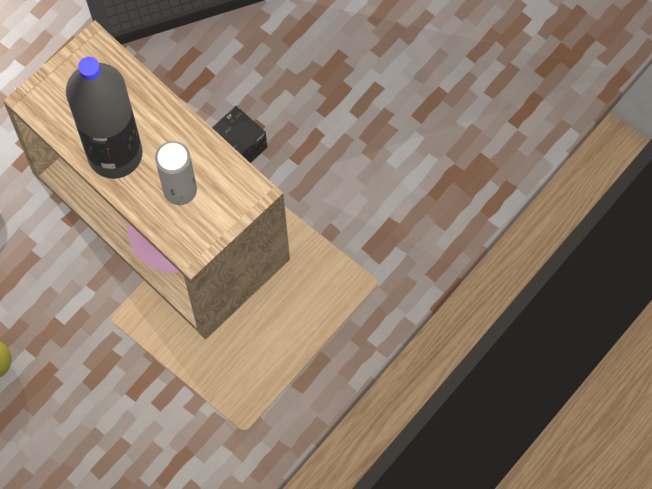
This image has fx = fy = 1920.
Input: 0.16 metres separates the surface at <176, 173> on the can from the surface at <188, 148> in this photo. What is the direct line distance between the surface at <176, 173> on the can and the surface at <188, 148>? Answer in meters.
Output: 0.16 metres.
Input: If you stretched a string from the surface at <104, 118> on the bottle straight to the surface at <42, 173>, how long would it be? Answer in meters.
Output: Approximately 0.54 metres.
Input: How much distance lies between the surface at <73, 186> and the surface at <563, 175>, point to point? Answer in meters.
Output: Approximately 1.37 metres.
